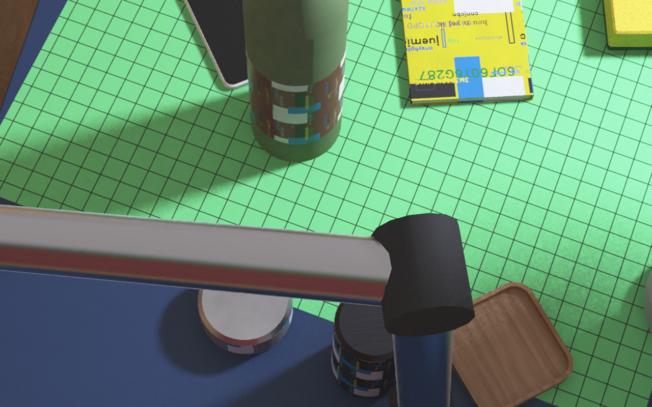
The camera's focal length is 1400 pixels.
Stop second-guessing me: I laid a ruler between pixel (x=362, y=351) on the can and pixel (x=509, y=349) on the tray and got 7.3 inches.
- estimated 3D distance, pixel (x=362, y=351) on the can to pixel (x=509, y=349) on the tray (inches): 7.3
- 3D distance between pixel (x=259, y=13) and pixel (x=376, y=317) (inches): 10.4
